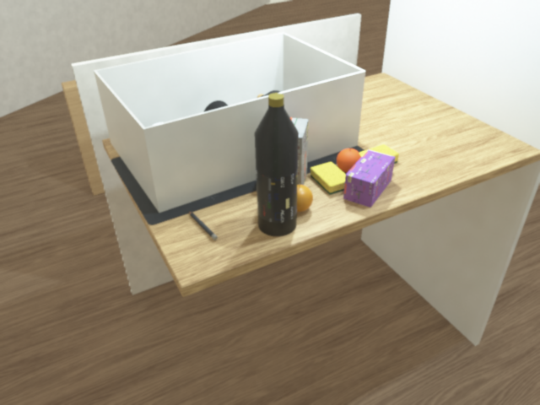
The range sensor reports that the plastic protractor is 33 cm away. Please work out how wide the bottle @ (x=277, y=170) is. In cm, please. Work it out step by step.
Distance from the camera ≈ 97.7 cm
Edge pixels: (256, 164), (297, 164)
Size in pixels = 297 - 256 = 41 px
Focal length ≈ 480 px
True size = distance from the camera × size in pixels / focal length = 97.7 × 41 / 480 = 8.3 cm
